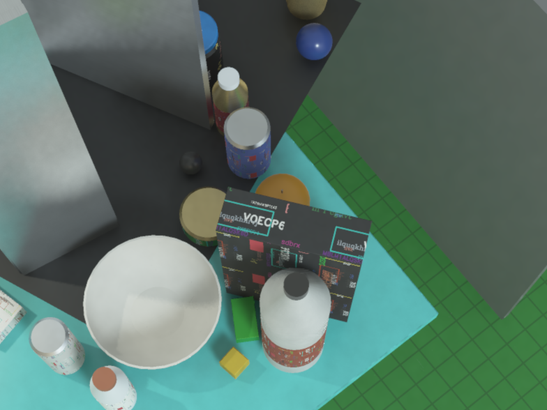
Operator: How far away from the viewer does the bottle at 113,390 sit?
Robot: 1.41 m or so.
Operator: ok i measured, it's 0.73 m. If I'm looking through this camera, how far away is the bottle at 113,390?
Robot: It's 0.73 m away.
